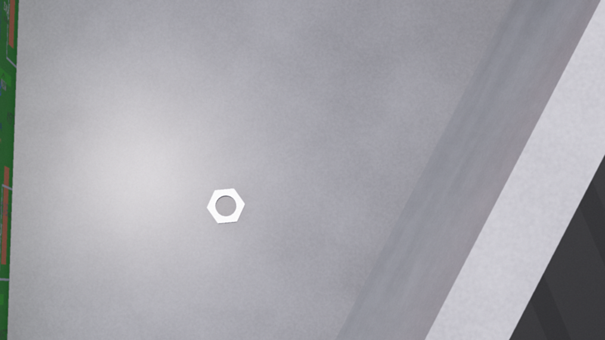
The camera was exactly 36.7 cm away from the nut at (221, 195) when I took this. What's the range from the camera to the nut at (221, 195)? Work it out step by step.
Distance ≈ 36.7 cm (as stated)
Answer: 36.7 cm
